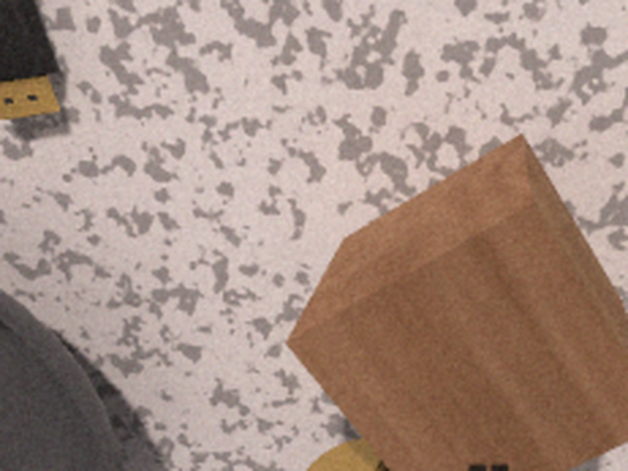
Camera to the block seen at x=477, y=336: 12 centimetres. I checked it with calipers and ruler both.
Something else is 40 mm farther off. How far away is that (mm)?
160 mm
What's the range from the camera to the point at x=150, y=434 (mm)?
211 mm
